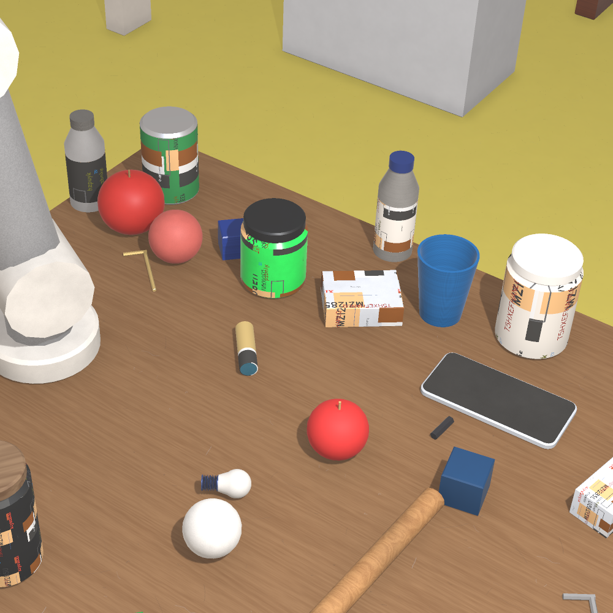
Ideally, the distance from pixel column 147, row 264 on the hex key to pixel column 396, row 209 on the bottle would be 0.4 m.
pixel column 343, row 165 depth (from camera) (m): 3.1
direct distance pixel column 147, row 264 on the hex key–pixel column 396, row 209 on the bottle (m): 0.3
